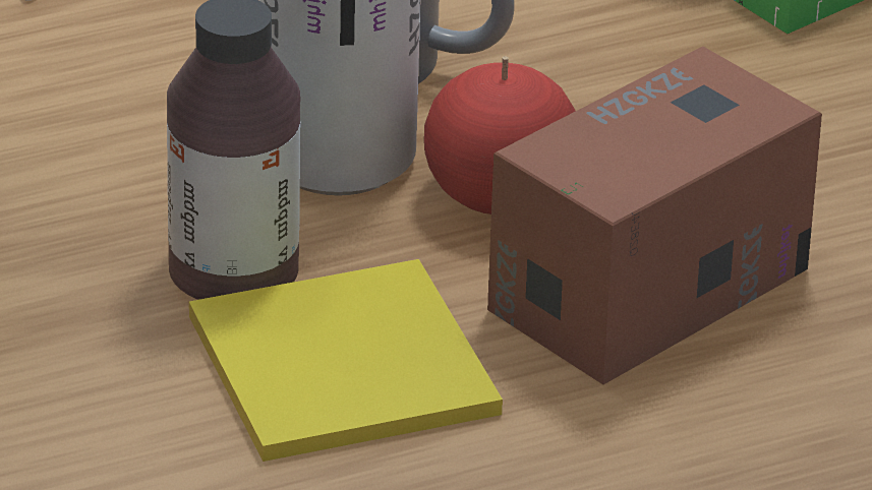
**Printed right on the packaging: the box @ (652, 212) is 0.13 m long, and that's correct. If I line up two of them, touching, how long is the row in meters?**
Going by the figure you gave, it's 0.26 m.

